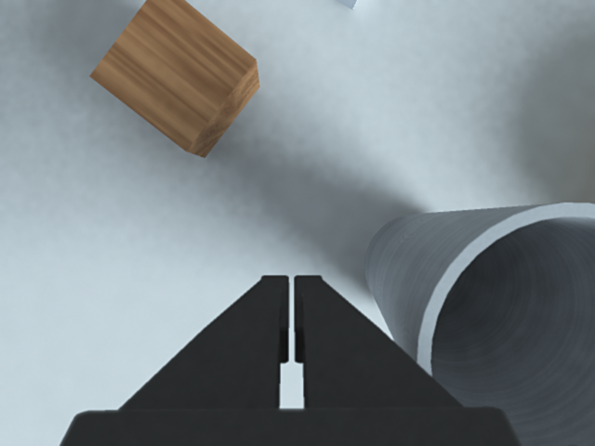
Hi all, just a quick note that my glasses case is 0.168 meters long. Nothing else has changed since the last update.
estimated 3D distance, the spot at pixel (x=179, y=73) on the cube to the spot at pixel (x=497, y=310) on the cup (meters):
0.142
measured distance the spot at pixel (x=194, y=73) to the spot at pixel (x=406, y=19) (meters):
0.097
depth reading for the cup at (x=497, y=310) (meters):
0.152
